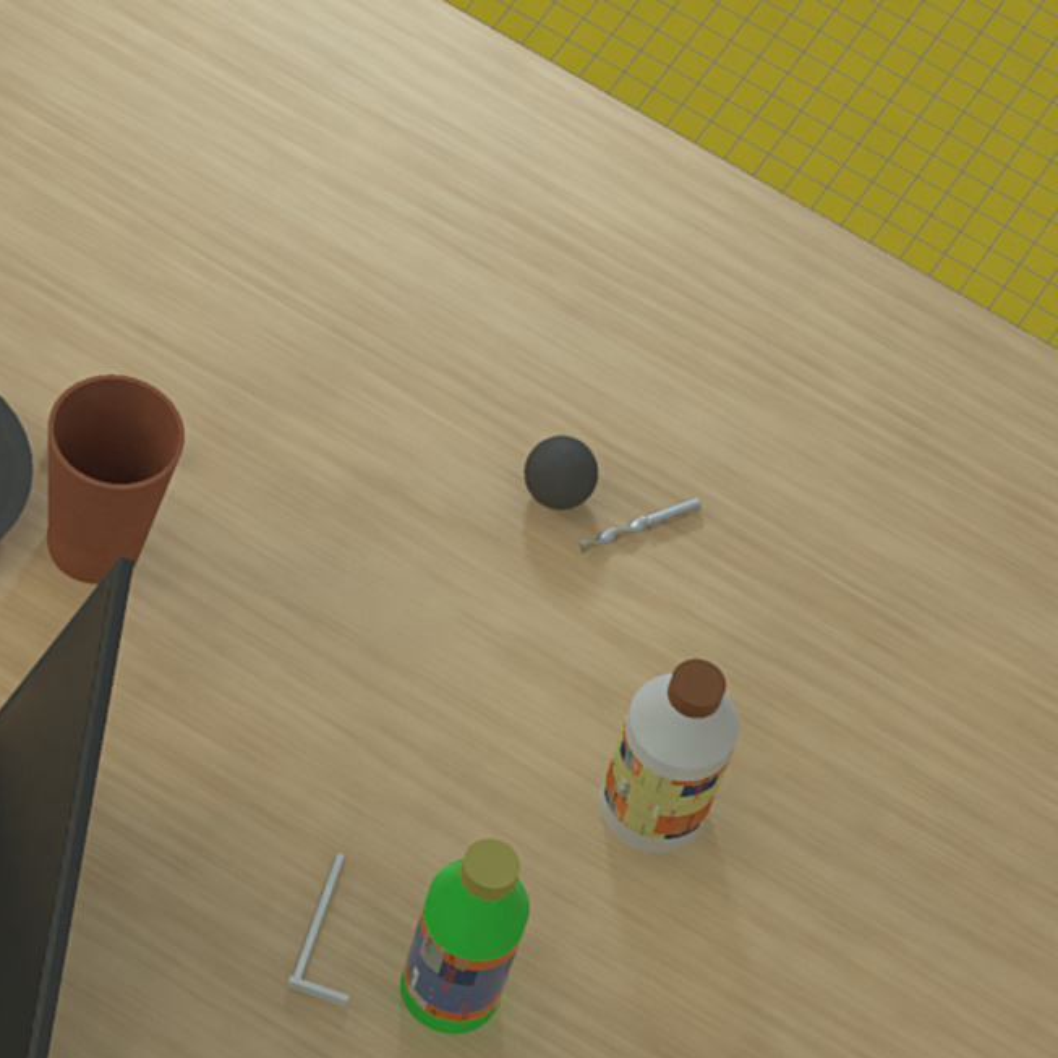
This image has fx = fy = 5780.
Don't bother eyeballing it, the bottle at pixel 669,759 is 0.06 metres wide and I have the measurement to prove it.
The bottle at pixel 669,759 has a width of 0.06 metres.
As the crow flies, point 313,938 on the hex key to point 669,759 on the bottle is 0.22 metres.
